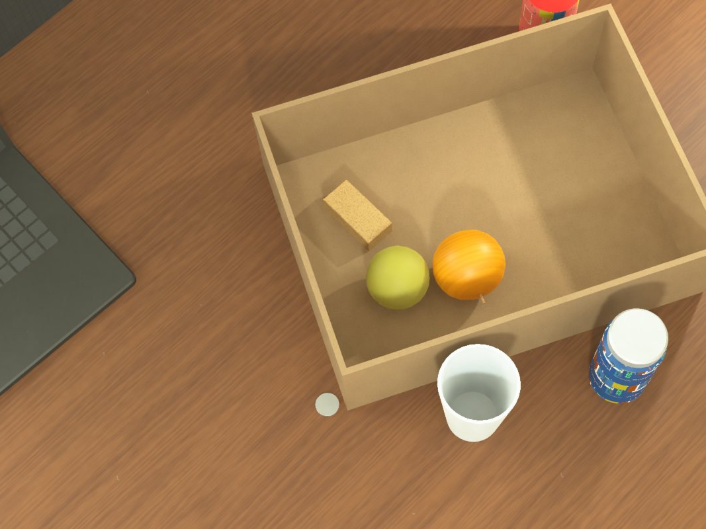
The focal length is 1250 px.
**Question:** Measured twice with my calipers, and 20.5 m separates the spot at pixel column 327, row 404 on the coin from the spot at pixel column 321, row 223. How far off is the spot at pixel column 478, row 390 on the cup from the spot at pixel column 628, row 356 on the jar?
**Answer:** 18.1 cm

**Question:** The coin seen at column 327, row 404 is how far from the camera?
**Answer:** 129.5 cm

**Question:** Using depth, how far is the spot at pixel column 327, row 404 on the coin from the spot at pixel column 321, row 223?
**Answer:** It looks closer to 20.5 cm, so I'd double-check that 20.5 m.

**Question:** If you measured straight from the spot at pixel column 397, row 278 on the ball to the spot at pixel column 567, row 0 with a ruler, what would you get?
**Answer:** 34.6 cm

